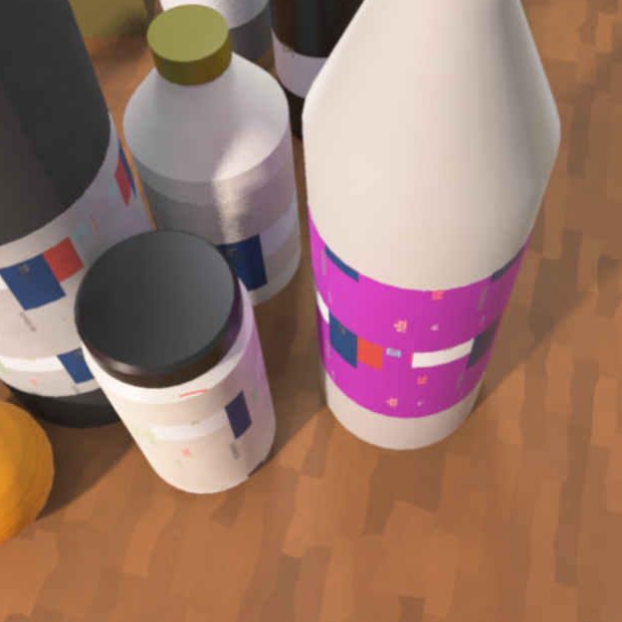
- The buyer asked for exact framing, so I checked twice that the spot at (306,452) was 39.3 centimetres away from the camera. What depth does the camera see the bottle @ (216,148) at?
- That's 32.8 centimetres.
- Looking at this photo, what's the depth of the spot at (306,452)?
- It's 39.3 centimetres away.
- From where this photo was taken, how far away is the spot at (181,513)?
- 38.3 centimetres from the camera.
